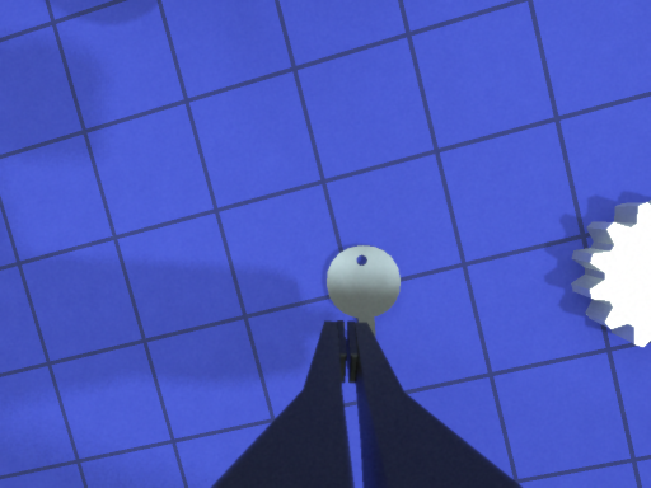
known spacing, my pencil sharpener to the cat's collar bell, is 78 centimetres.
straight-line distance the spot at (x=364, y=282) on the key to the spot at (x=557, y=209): 7.5 centimetres
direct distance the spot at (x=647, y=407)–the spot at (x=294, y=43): 18.7 centimetres
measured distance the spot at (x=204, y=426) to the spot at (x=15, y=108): 14.8 centimetres
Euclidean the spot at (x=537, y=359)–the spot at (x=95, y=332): 17.4 centimetres
